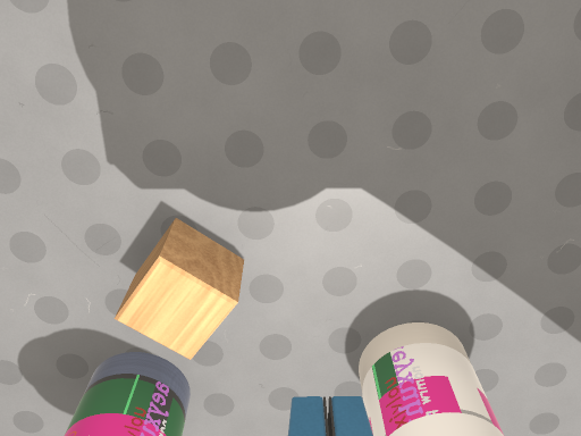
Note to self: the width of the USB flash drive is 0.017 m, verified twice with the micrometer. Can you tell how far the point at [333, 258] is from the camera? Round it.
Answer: 0.24 m
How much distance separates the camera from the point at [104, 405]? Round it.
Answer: 0.23 m
